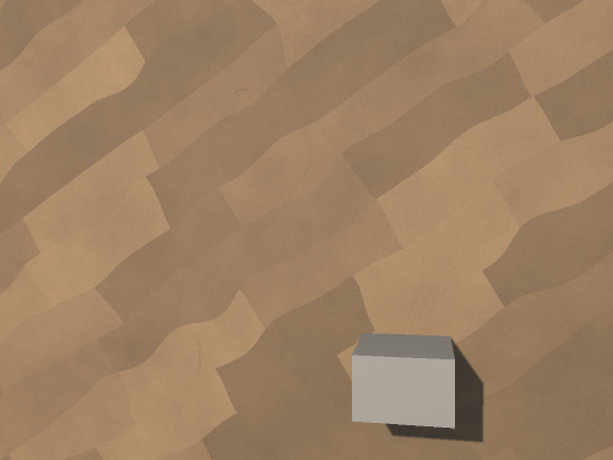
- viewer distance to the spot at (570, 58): 0.21 metres
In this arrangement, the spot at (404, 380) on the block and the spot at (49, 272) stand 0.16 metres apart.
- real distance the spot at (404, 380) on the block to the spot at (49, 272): 0.16 metres
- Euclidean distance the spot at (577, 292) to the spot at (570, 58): 0.08 metres
